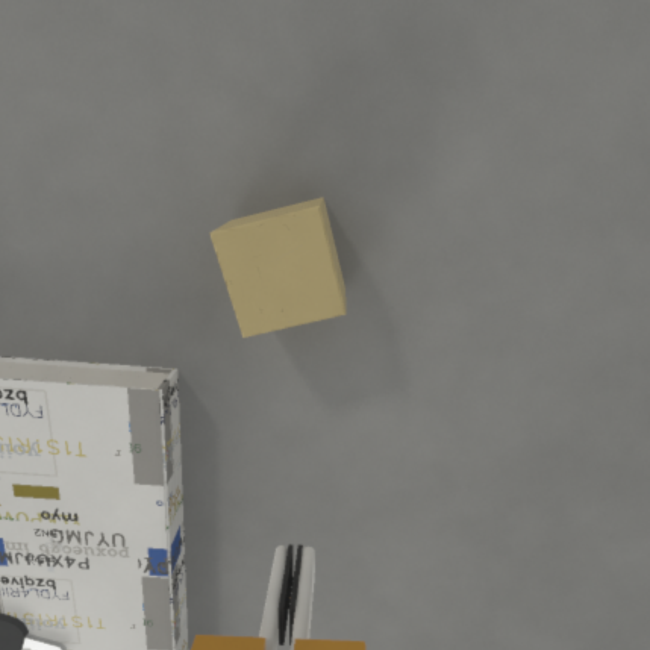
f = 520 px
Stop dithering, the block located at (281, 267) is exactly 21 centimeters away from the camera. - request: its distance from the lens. 21 centimeters
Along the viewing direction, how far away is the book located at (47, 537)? 27.5 centimeters
